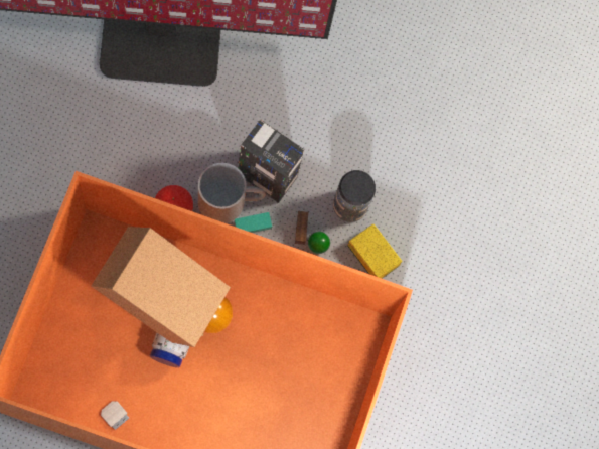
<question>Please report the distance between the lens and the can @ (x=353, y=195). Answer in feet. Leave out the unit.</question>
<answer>8.6</answer>
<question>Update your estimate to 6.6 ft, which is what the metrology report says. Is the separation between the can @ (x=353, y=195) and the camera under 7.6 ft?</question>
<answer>Yes.</answer>
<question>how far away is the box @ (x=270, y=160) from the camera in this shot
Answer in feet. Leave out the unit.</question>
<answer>6.5</answer>
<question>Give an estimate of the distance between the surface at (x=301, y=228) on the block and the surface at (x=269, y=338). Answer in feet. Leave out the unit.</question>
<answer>0.5</answer>
